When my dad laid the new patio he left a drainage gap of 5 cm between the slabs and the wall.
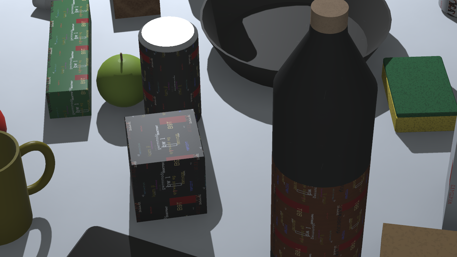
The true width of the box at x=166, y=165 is 7.6 cm.
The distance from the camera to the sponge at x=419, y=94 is 117.1 cm.
